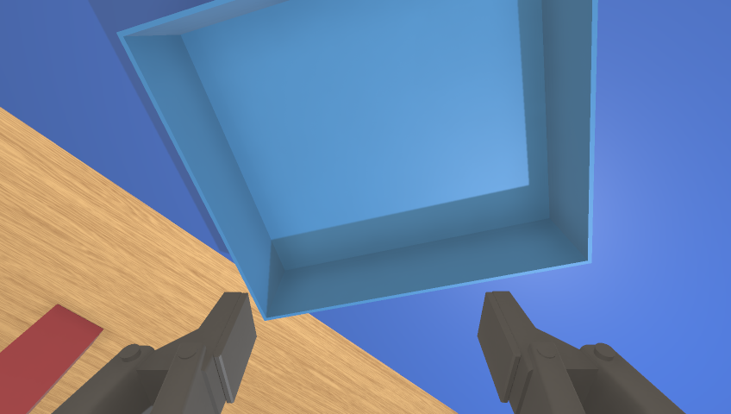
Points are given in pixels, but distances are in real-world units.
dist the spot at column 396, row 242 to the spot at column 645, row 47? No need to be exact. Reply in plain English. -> 0.27 metres
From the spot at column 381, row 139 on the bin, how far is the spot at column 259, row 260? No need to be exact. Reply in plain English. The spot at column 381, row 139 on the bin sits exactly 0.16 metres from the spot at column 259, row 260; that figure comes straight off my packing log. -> It's 0.16 metres.
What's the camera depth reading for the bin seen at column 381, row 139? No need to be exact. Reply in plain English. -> The camera is 0.32 metres from the bin seen at column 381, row 139.
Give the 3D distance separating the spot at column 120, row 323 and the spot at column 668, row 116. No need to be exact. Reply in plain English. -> 1.66 metres
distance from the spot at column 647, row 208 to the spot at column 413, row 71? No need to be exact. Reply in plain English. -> It comes to 0.26 metres.
